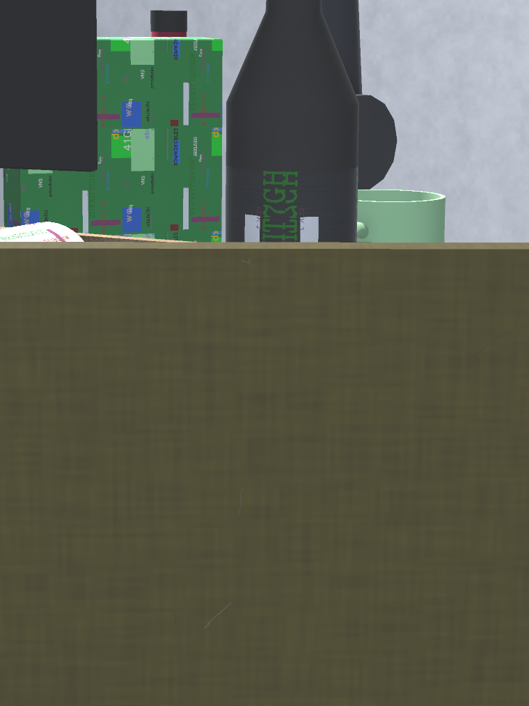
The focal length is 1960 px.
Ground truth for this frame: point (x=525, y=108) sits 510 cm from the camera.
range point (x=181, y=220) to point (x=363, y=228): 23.8 cm.
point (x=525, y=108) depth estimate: 510 cm.
